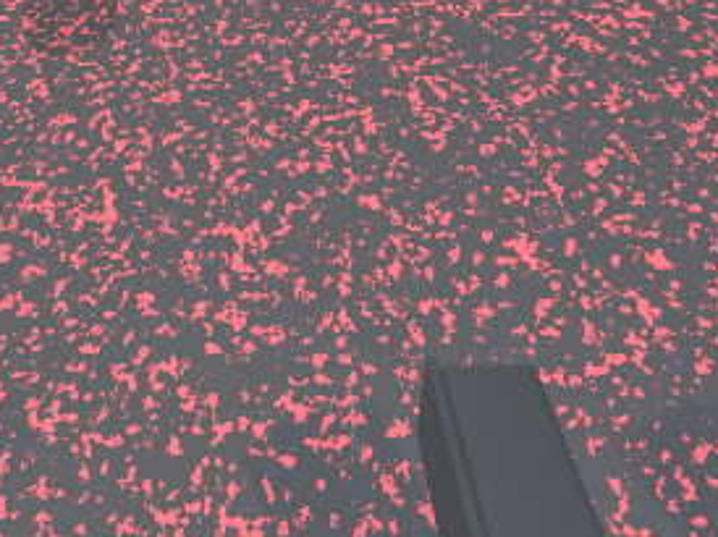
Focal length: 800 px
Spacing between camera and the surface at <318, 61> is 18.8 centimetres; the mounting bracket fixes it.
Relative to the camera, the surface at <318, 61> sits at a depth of 18.8 centimetres.
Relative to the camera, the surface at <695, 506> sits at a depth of 13.7 centimetres.
